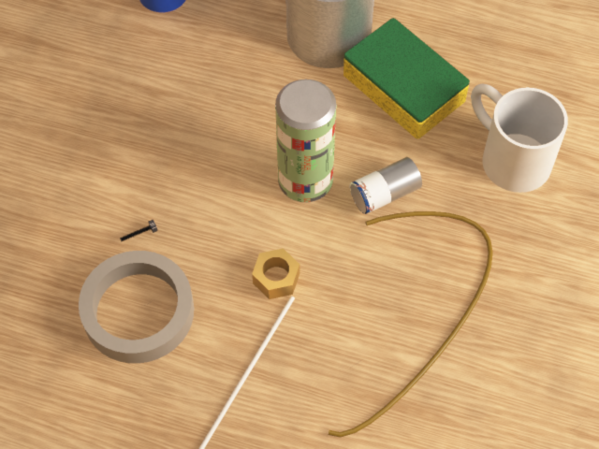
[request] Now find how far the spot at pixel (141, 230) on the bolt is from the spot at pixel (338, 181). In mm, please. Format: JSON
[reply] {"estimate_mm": 195}
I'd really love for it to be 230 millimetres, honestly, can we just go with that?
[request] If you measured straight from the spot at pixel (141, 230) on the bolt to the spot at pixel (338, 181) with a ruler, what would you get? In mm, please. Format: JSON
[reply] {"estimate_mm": 195}
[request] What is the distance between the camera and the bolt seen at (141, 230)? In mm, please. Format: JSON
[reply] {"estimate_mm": 1089}
